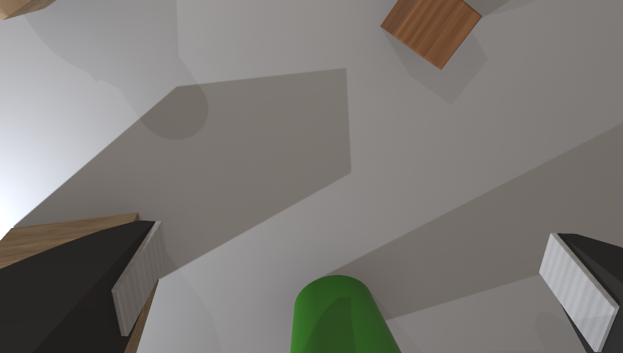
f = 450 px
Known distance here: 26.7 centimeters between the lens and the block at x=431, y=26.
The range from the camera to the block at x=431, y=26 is 26.7 centimeters.
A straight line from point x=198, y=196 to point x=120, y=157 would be 6.3 centimeters long.
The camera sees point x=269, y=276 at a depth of 38.8 centimeters.
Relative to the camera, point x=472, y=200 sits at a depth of 37.3 centimeters.
